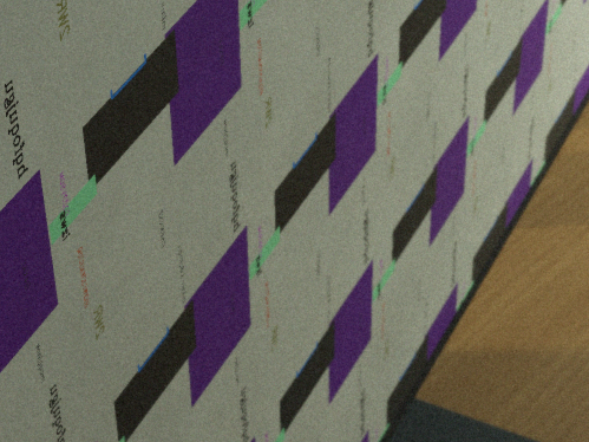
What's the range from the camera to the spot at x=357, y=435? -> roughly 608mm
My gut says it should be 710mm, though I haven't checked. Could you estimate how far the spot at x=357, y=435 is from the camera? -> roughly 608mm
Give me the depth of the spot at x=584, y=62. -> roughly 765mm
